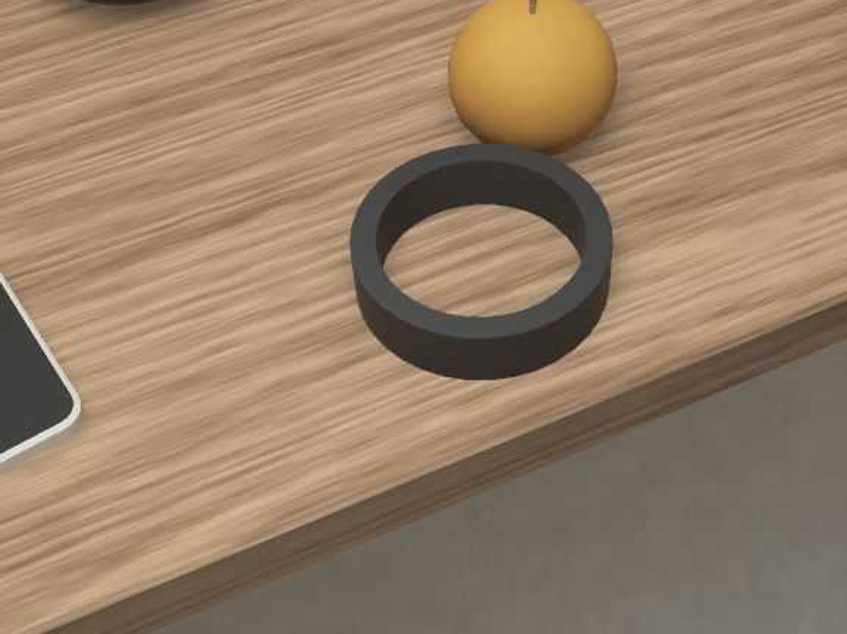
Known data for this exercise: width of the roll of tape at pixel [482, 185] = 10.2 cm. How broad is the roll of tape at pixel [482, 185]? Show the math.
Actual size = 10.2 cm (from the question)
So the width is 10.2 cm.
